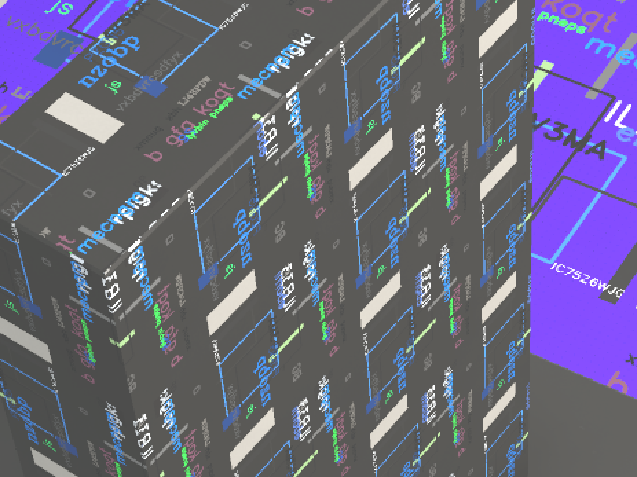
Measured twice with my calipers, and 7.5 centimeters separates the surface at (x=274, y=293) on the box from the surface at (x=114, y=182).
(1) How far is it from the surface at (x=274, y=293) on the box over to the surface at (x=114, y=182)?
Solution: 7.5 centimeters
